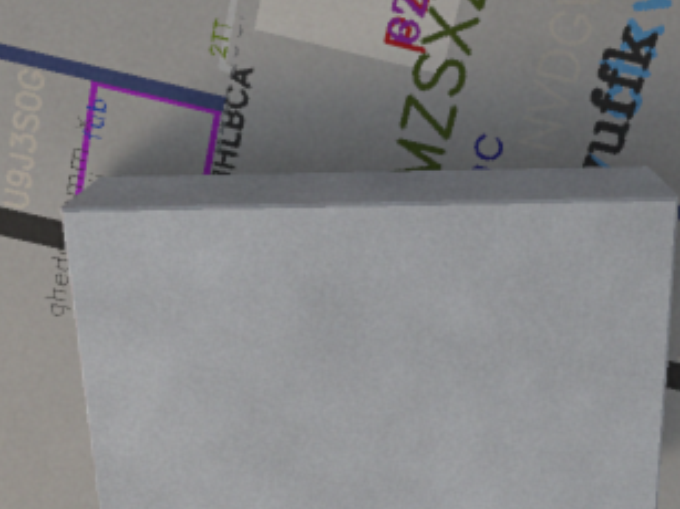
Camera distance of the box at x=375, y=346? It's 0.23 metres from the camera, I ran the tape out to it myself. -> The camera is 0.23 metres from the box at x=375, y=346.
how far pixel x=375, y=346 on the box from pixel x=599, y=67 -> I get 0.083 metres.
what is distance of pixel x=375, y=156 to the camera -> The depth is 0.25 metres.
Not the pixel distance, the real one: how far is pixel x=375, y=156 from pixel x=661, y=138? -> I get 0.068 metres.
